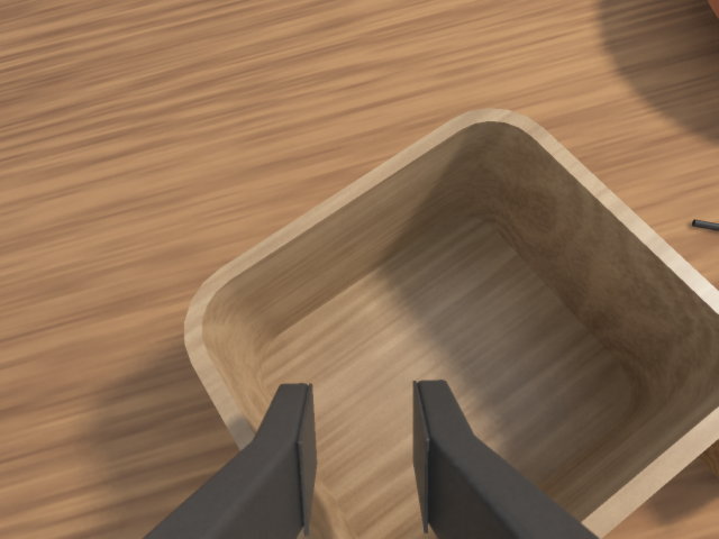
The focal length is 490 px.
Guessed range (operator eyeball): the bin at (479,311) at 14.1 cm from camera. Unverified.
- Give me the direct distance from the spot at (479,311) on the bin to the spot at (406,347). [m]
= 0.033
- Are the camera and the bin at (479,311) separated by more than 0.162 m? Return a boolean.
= true
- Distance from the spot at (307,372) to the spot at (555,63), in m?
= 0.193
